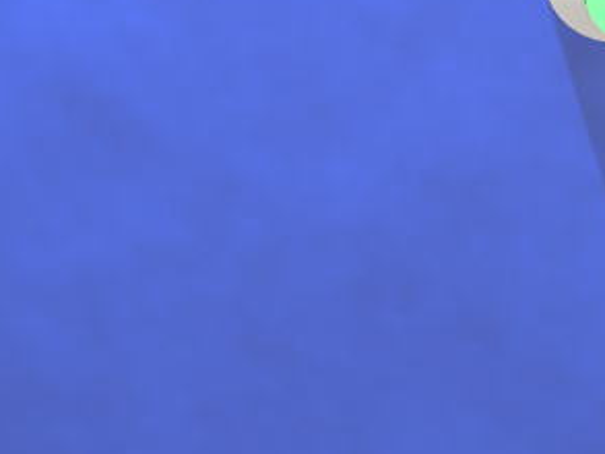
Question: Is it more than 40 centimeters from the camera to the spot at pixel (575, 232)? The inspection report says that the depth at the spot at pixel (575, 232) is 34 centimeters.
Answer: No.

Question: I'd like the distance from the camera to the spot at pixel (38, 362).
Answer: 38 centimeters.

